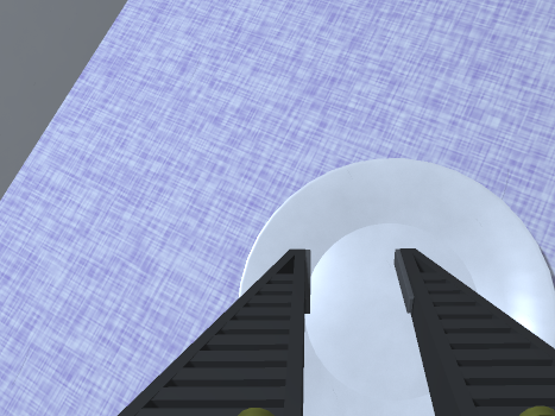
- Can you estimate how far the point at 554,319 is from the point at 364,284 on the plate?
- 5.7 inches
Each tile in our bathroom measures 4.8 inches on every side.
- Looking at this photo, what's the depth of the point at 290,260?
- 4.8 inches
